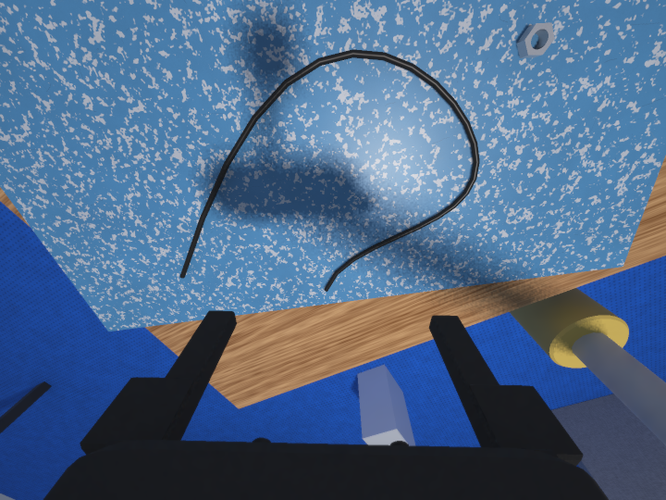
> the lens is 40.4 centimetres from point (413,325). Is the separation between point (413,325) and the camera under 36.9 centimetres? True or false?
False
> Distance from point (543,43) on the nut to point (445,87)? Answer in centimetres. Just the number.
8.9
